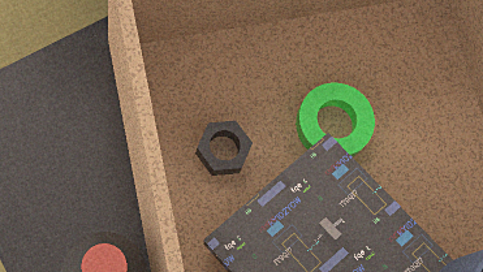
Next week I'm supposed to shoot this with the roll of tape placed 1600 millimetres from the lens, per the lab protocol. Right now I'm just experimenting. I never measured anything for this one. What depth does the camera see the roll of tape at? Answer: 927 millimetres.
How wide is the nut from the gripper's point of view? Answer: 38 millimetres.
